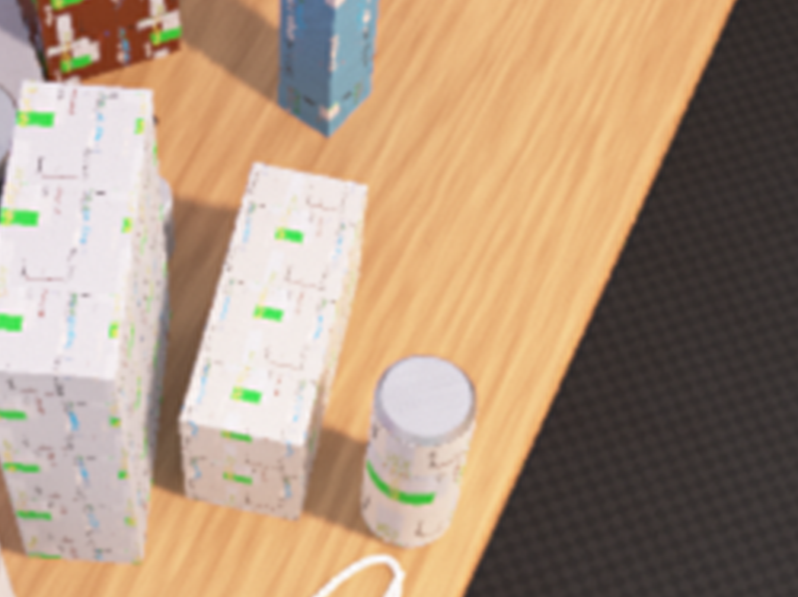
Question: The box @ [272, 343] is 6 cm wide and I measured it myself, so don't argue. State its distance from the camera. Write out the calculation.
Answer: True size = 6.0 cm (as stated)
Edge pixels: (210, 325), (337, 357)
Size in pixels = √((337 - 210)² + (357 - 325)²) = 131 px
Focal length ≈ 1850 px
Distance = focal length × true size / size in pixels = 1850 × 6.0 / 131 = 84.7 cm
